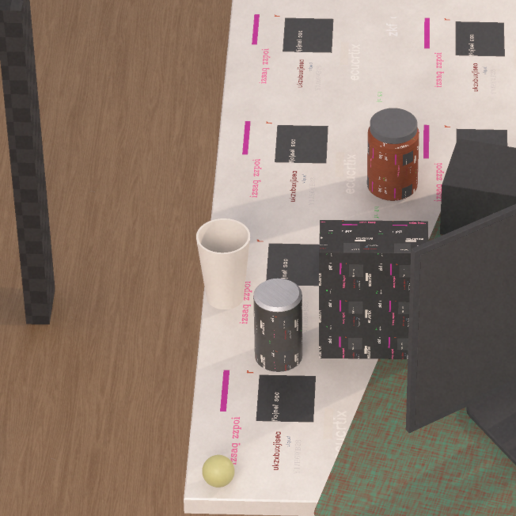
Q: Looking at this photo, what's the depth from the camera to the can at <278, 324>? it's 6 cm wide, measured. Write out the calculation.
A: True span ≈ 6.0 cm (your figure)
Opposite edges: (254, 325), (301, 325)
Span in the image = 301 − 254 = 47 px
Focal length ≈ 2700 px
Depth = focal length × true span ÷ span in the image = 2700 × 6.0 ÷ 47 = 344.7 cm
